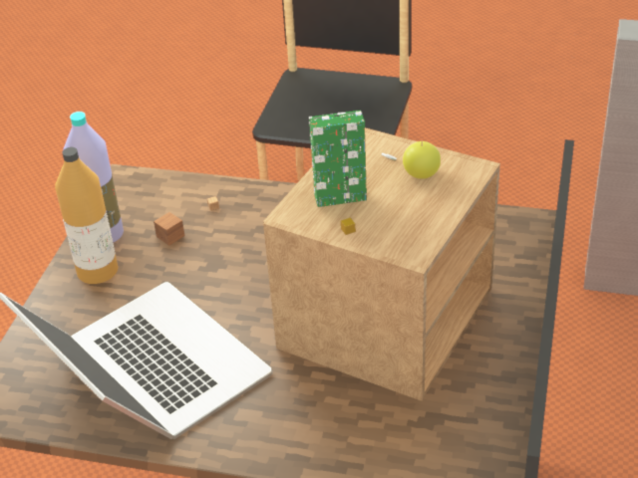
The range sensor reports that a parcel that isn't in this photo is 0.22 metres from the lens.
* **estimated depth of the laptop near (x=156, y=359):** 2.18 metres
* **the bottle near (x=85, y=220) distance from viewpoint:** 2.27 metres
